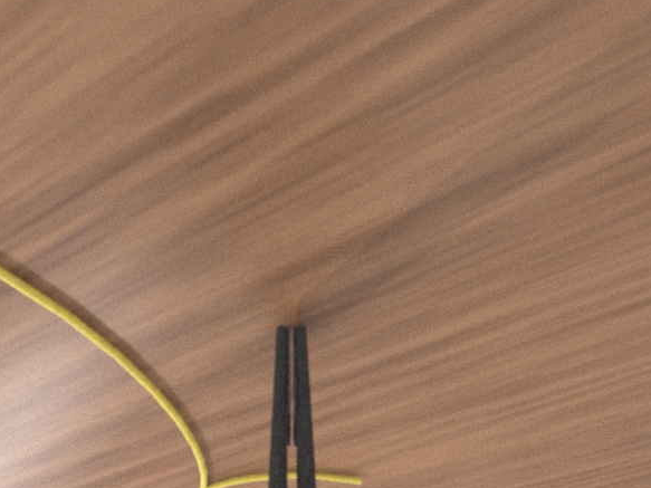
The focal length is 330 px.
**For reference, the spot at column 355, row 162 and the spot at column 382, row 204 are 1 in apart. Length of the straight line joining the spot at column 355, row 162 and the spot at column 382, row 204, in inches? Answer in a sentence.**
I get 1 in.

